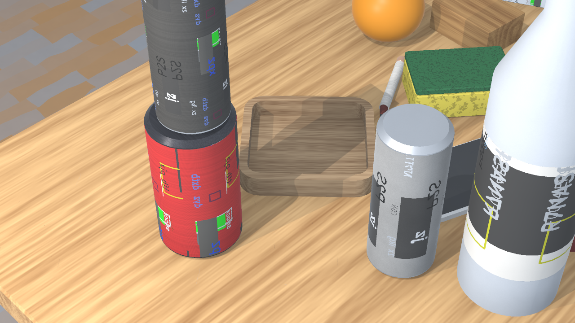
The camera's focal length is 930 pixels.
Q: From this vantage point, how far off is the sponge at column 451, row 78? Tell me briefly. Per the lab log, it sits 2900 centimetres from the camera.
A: That 2900 centimetres doesn't fit this picture. I'd estimate 83 centimetres.
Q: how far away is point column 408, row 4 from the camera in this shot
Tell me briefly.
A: The camera is 88.5 centimetres from point column 408, row 4.
